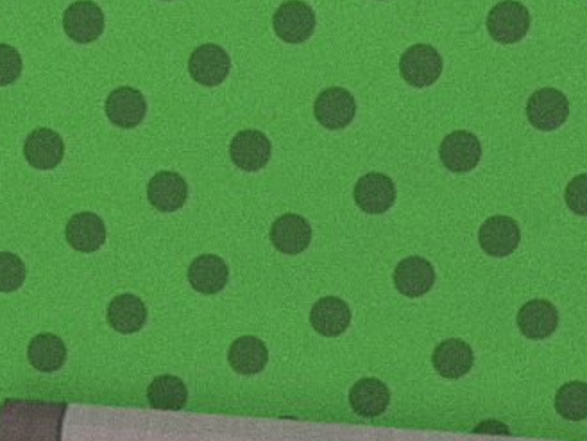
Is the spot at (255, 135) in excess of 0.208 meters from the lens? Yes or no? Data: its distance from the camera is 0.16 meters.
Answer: No
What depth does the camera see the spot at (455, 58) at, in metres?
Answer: About 0.161 meters
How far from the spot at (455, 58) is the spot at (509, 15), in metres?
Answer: About 0.012 meters
